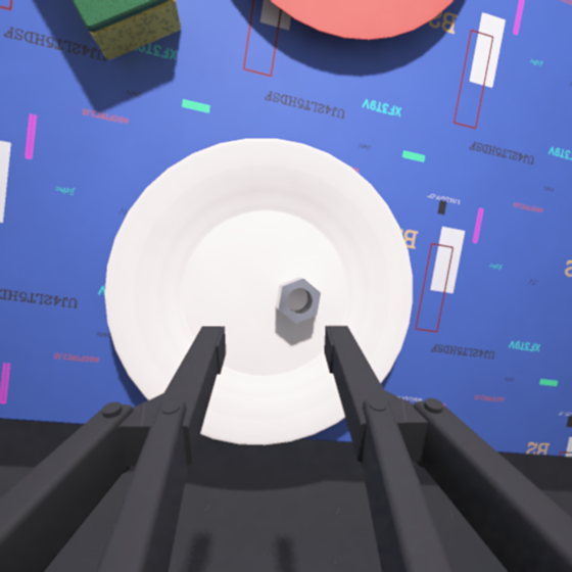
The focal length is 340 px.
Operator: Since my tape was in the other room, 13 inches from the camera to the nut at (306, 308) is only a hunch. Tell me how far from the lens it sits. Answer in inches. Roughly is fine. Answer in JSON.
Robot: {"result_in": 11}
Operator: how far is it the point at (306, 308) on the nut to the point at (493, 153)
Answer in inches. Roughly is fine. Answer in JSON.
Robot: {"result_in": 9}
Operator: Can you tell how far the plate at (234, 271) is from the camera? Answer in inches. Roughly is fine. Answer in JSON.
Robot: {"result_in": 11}
